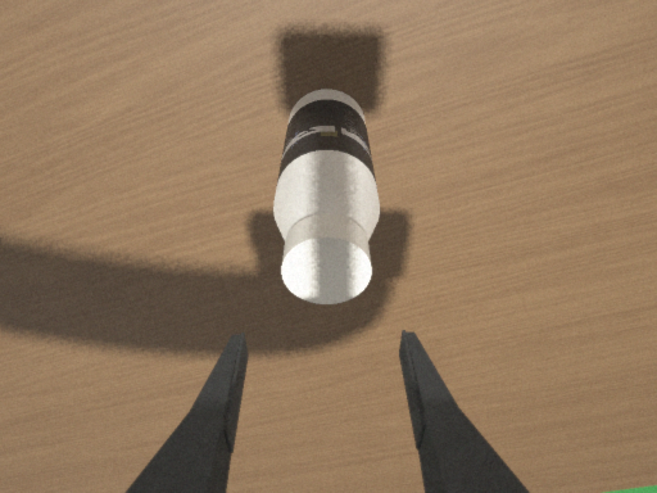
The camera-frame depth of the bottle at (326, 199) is 0.15 meters.
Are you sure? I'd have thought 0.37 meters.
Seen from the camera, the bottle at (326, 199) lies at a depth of 0.15 meters.
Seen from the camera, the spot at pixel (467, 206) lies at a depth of 0.27 meters.
